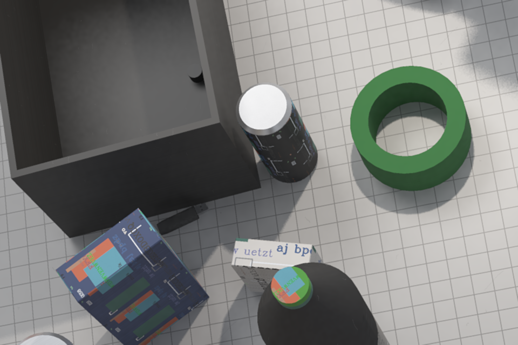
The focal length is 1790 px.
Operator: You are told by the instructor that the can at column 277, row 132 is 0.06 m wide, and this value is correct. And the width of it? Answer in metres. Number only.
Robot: 0.06
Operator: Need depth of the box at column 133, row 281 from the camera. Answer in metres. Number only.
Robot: 1.85
